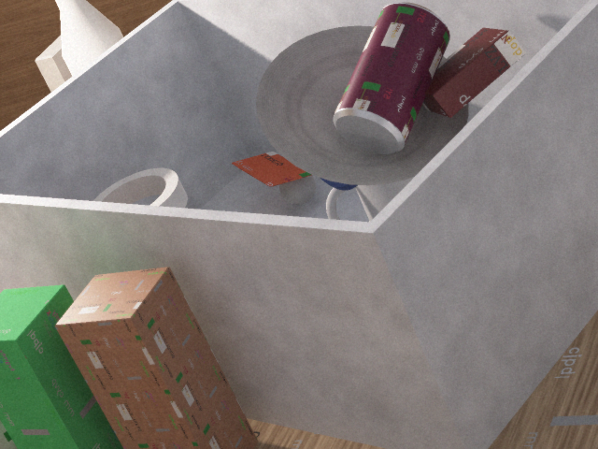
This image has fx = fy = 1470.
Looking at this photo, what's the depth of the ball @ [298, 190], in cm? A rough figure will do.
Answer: 159 centimeters.
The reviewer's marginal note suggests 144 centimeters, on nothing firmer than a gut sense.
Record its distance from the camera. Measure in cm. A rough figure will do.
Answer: 159 centimeters.
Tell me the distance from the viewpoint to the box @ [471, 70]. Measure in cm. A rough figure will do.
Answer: 125 centimeters.
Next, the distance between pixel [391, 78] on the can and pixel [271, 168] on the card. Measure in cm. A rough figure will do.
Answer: 37 centimeters.
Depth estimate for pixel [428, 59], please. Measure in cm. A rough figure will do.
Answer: 127 centimeters.
